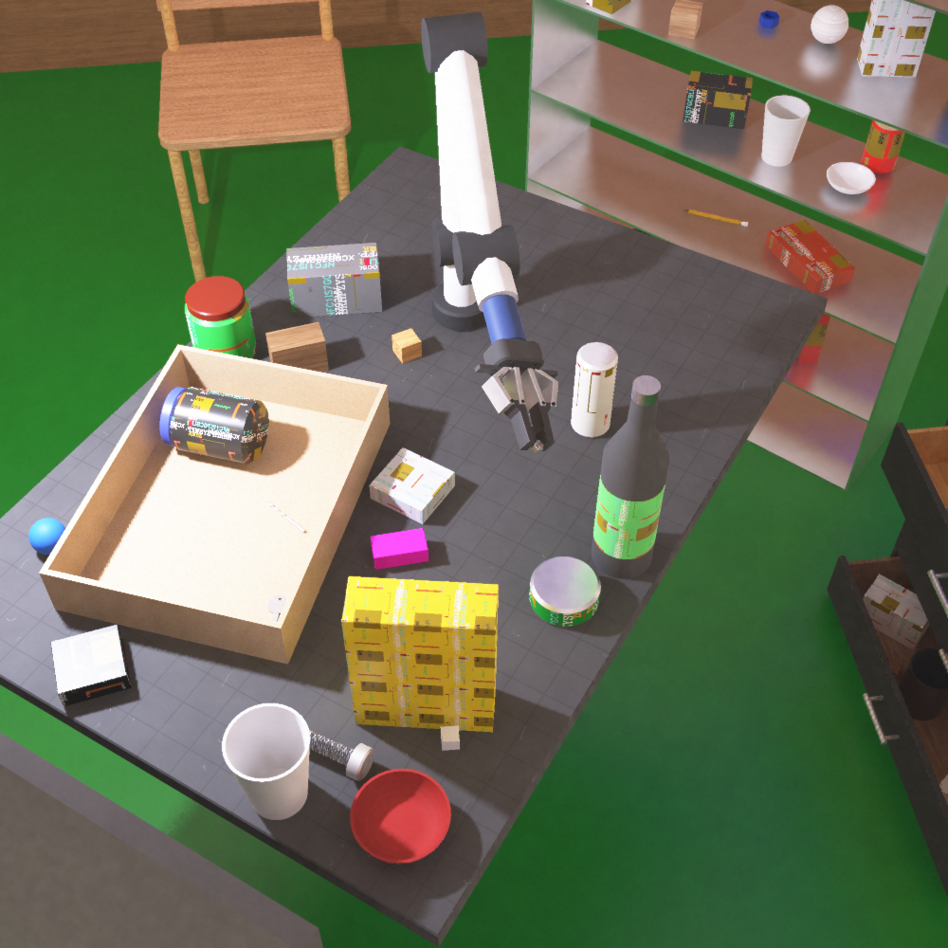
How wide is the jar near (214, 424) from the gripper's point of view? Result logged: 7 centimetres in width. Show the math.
Physical size = 7.0 cm (from the question)
There's nothing to calculate: the width is 7.0 cm.
